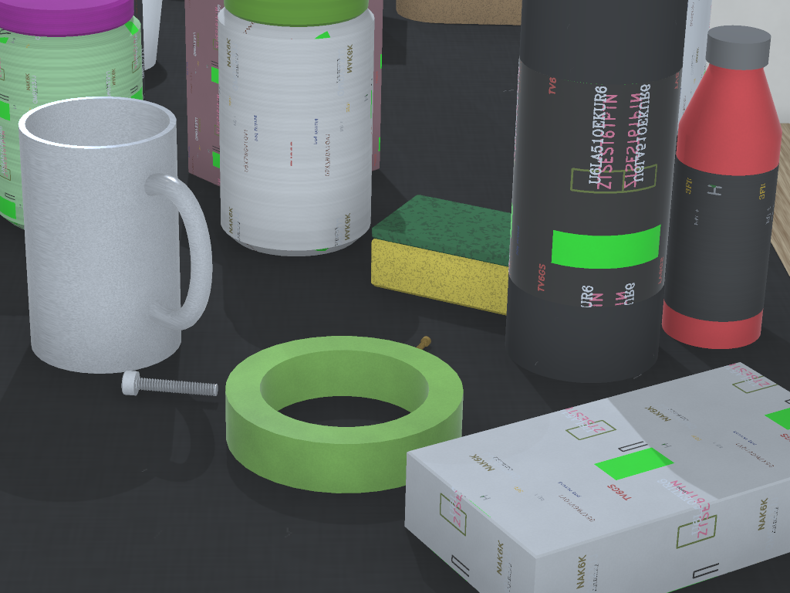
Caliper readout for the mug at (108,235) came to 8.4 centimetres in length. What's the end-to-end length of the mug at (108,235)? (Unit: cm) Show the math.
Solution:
True size = 8.4 cm (your figure)
There's nothing to calculate: the length is 8.4 cm.
